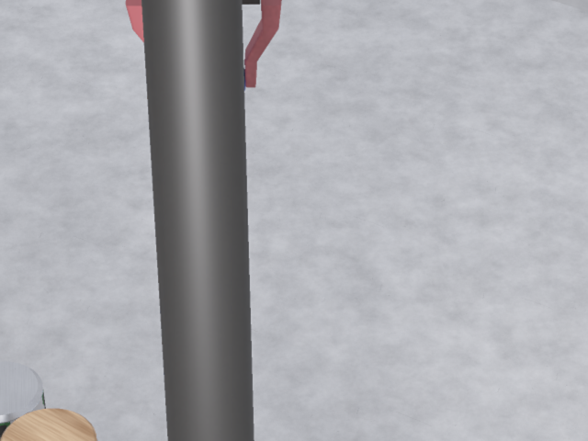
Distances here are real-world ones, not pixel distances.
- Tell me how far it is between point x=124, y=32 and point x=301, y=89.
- 0.44 m
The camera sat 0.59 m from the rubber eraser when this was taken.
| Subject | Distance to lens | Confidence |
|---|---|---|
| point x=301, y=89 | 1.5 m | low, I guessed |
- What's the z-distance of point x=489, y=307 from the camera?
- 3.09 m
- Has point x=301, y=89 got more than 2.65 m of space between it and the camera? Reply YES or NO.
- YES
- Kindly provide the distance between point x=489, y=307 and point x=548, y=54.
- 0.82 m
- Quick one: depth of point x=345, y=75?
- 3.66 m
